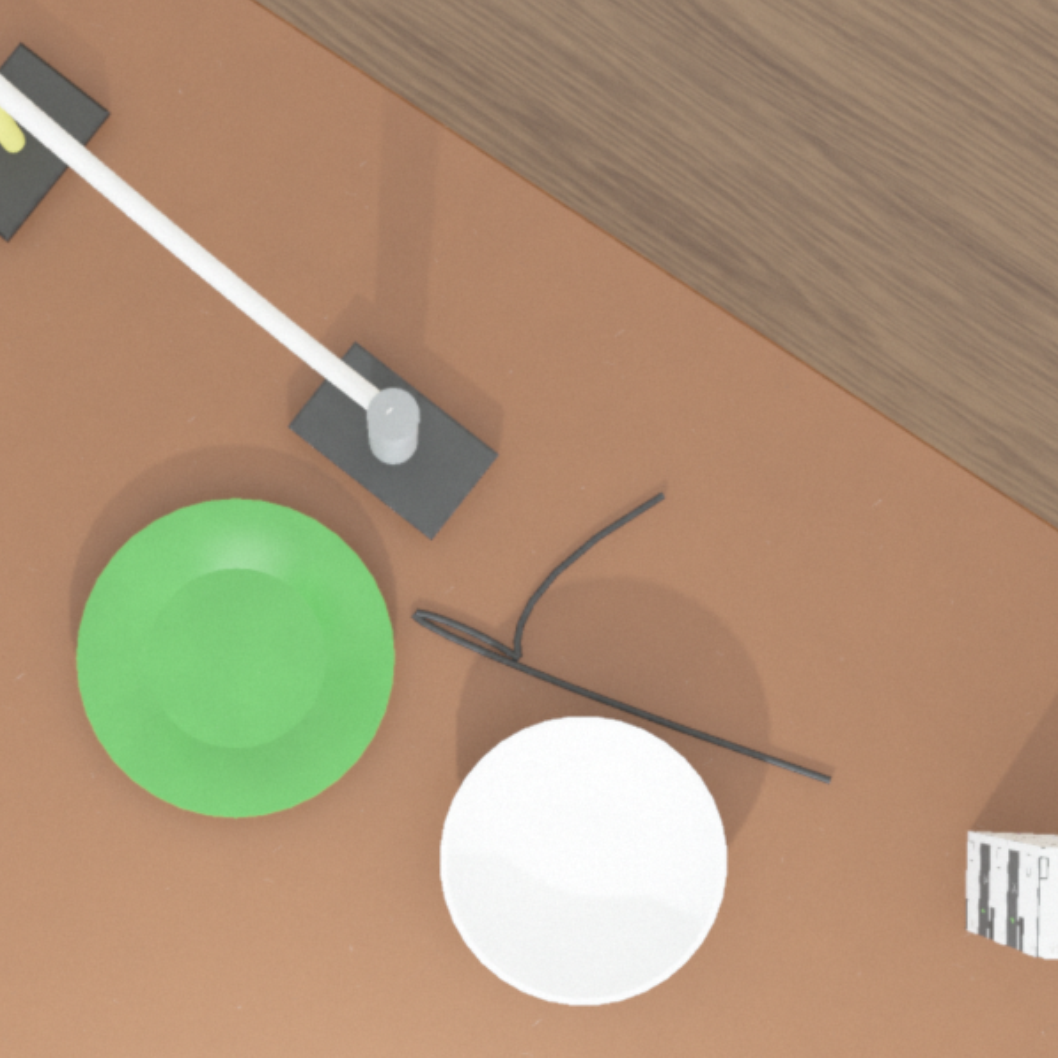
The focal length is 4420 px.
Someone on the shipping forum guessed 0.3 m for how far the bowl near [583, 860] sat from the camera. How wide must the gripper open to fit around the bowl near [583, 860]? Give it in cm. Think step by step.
Distance from the camera ≈ 256.1 cm
Edge pixels: (442, 861), (725, 861)
Span in pixels = 725 - 442 = 283 px
Physical span = distance from the camera · span in pixels / focal length = 256.1 · 283 / 4420 = 16.4 cm
